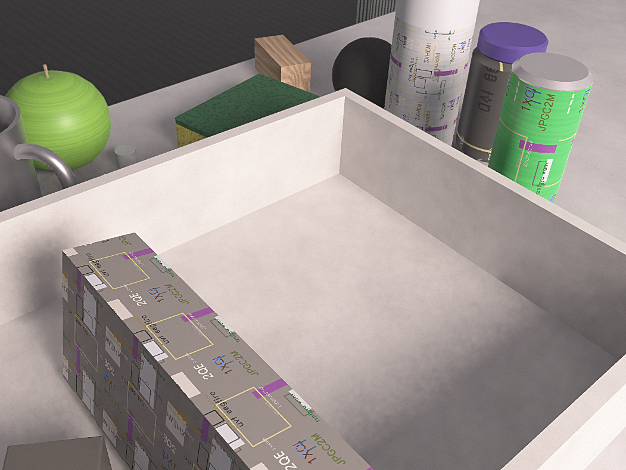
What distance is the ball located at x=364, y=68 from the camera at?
It's 614mm away.
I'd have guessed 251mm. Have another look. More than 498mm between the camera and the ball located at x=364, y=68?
yes
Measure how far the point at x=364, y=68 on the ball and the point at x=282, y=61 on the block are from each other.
About 97mm apart.
